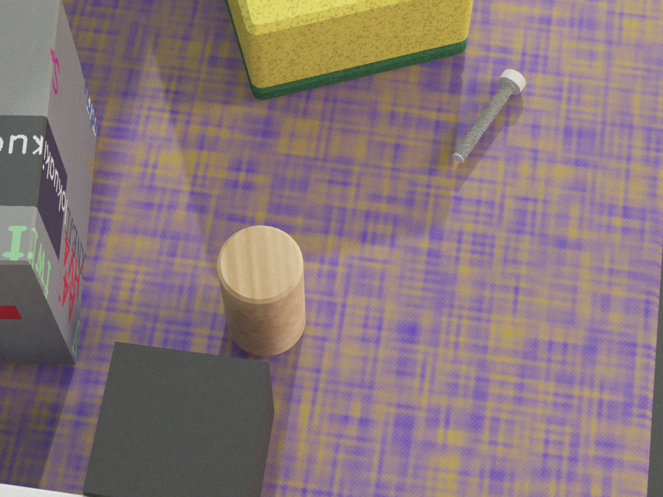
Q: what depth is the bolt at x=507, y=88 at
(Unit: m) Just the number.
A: 0.445
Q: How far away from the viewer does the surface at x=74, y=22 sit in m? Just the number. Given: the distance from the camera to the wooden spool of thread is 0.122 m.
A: 0.462
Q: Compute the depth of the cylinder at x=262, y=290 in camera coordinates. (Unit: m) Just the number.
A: 0.381
